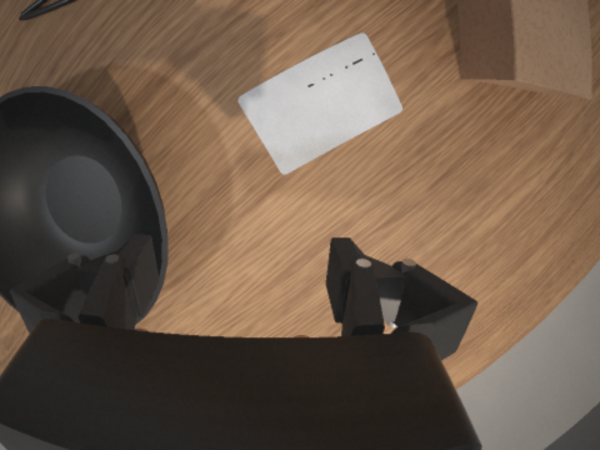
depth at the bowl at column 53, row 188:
17.2 cm.
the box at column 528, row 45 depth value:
12.3 cm.
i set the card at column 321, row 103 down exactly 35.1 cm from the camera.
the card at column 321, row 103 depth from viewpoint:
35.1 cm.
